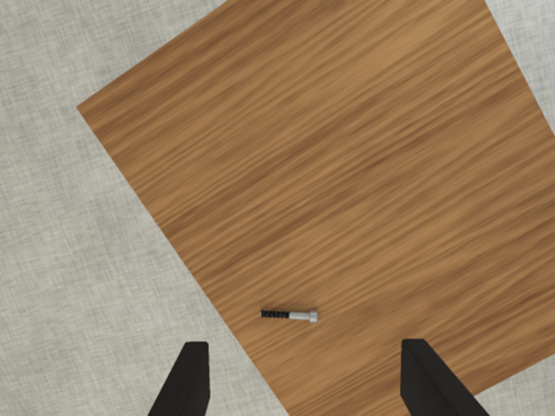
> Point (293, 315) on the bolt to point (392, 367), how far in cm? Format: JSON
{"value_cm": 10.9}
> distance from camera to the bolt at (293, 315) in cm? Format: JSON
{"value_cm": 33.3}
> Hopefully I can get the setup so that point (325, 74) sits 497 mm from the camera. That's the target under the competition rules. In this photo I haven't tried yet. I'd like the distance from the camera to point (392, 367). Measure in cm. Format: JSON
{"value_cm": 35}
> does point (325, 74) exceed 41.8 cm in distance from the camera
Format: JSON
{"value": false}
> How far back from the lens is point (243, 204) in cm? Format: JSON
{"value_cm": 32.8}
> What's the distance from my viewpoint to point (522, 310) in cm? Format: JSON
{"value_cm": 33.8}
